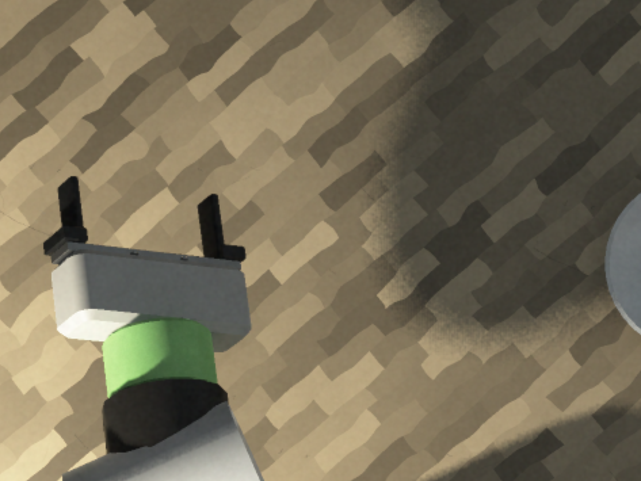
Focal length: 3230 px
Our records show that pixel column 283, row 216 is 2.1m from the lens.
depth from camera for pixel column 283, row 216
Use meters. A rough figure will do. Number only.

2.1

